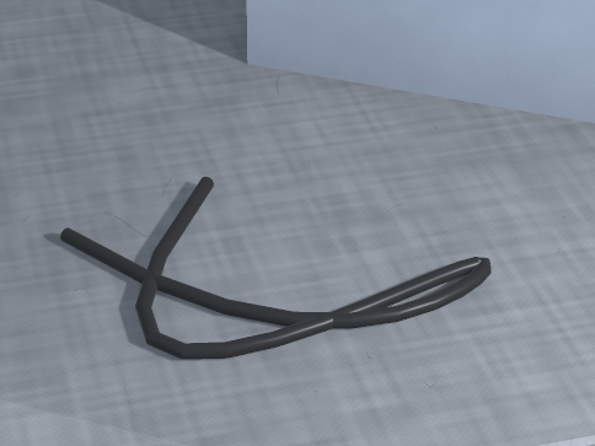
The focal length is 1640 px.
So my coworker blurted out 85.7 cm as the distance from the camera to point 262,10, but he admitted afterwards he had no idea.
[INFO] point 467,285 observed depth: 58.8 cm.
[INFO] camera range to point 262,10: 72 cm.
